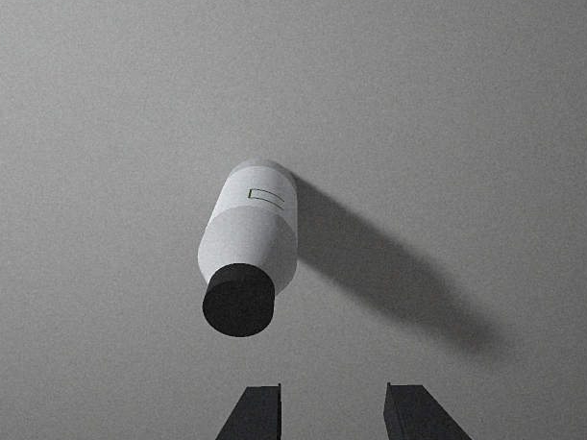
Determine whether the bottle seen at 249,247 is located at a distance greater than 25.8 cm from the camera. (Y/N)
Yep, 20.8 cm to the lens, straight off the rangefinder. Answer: N
